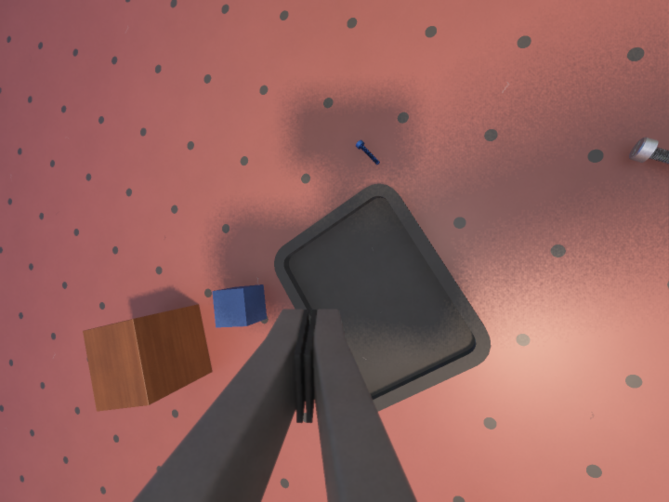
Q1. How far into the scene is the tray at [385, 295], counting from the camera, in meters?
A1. Roughly 0.21m from the viewpoint.

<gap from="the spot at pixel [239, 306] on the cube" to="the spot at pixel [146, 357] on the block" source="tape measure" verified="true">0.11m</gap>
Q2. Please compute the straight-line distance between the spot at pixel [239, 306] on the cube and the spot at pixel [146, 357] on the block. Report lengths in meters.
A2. I get 0.11m.

